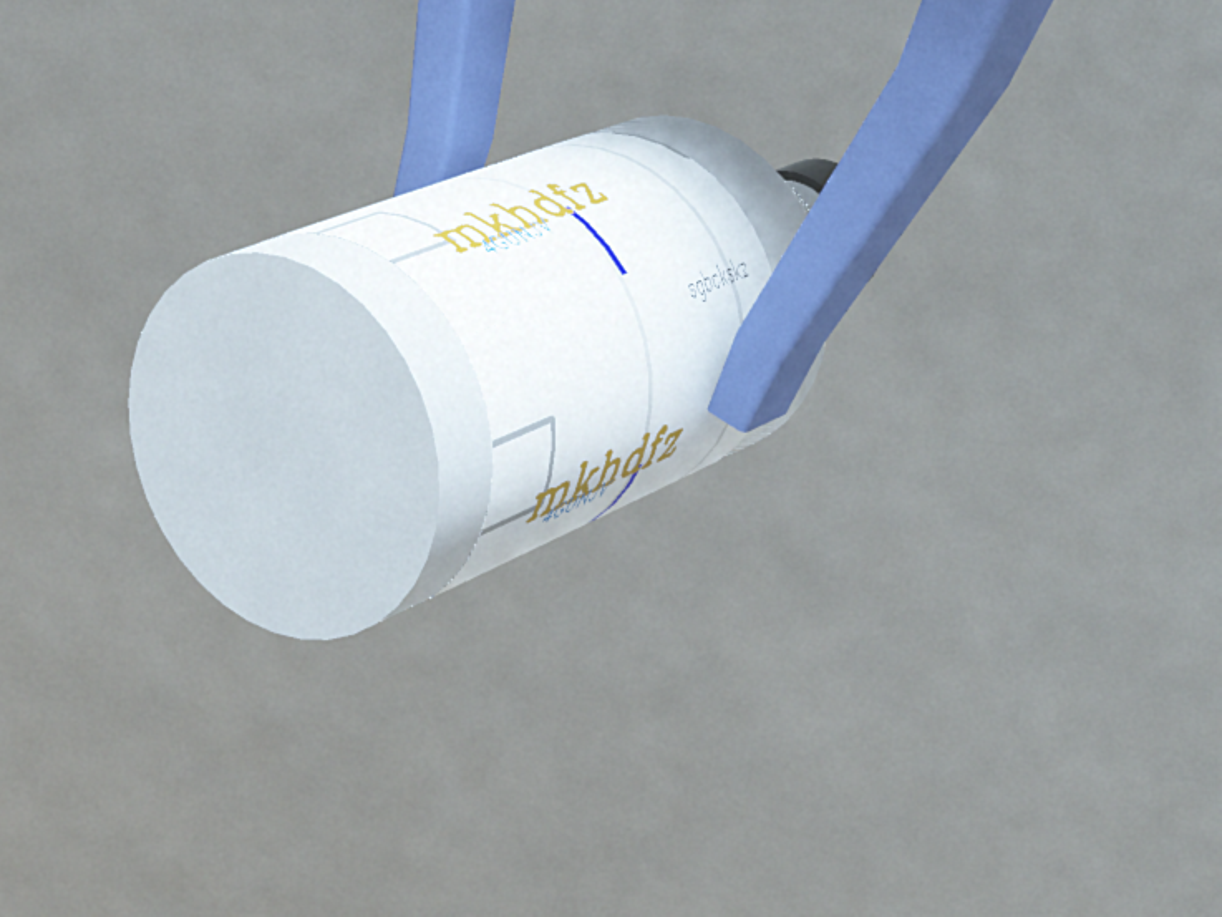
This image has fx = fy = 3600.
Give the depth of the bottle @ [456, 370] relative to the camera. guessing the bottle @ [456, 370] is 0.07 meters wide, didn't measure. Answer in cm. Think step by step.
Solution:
Physical size ≈ 6.7 cm
Edges: (443, 181), (560, 534)
Size in the image = sqrt((560 - 443)^2 + (534 - 181)^2) = 372 px
Depth = focal length * physical size / size in the image = 3600 * 6.7 / 372 = 64.8 cm
